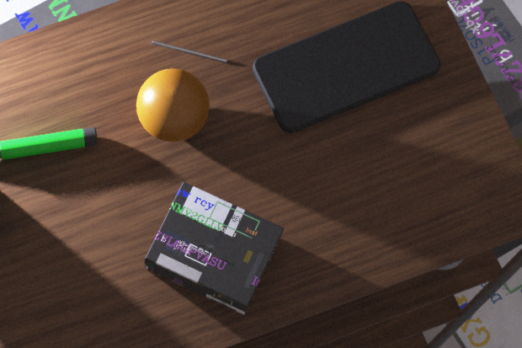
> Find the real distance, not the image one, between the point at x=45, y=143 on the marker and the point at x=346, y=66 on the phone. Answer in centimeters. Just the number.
24.9
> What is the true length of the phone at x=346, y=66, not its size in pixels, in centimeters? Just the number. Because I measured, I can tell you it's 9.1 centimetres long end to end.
9.1
